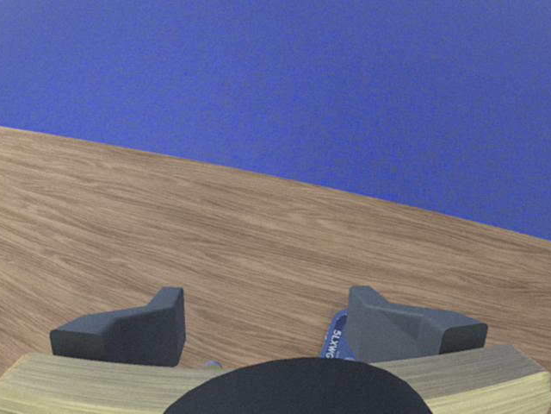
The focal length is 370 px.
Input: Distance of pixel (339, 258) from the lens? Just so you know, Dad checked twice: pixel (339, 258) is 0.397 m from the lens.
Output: 0.397 m.
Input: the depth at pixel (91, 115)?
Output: 1.876 m.
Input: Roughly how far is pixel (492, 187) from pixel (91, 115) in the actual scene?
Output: 2.082 m.
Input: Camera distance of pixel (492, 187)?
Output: 1.491 m.
